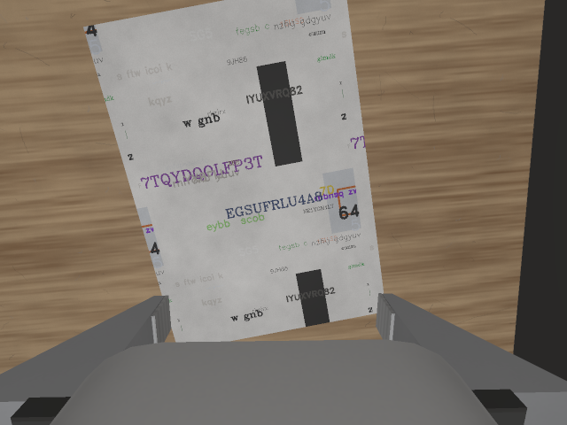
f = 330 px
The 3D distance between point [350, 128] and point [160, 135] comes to 16 cm.
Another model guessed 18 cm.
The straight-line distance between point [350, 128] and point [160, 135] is 16 cm.
